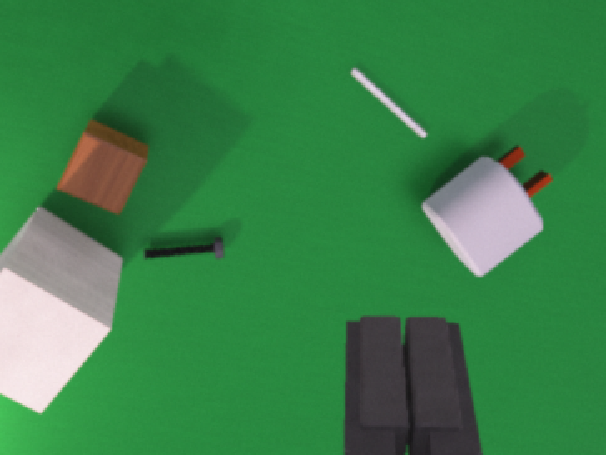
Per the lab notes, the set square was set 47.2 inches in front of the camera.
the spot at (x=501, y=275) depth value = 15 inches
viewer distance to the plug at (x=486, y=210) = 12.4 inches
